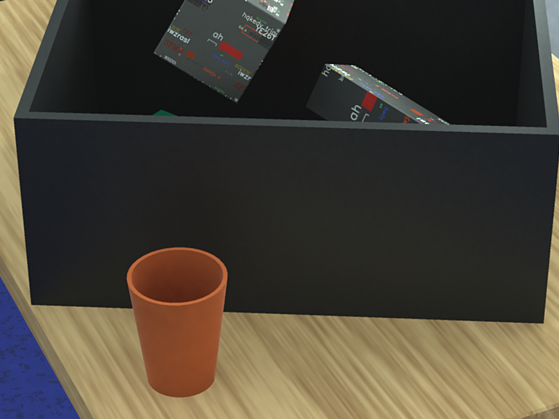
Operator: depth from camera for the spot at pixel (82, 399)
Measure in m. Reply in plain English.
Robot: Maybe 1.36 m.
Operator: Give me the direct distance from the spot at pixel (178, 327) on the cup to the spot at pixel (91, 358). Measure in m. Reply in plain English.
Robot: They're about 0.11 m apart.
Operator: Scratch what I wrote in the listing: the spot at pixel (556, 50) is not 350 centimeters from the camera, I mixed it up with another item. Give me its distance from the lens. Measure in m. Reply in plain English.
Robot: Around 2.05 m.
